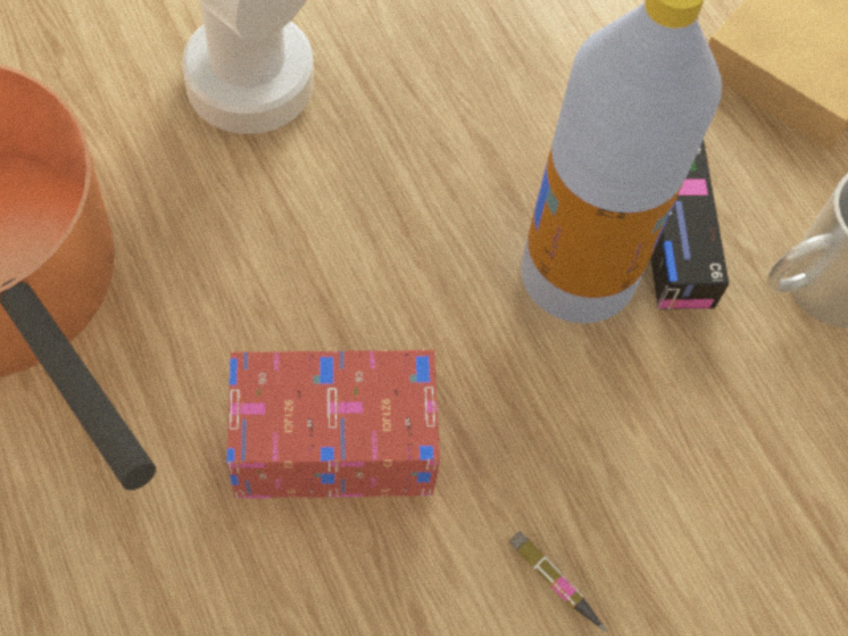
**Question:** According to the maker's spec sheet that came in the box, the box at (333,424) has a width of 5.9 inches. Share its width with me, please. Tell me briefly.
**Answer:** The width of the box at (333,424) is 5.9 inches.

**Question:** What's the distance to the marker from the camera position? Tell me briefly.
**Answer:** Relative to the camera, the marker sits at a depth of 35.5 inches.

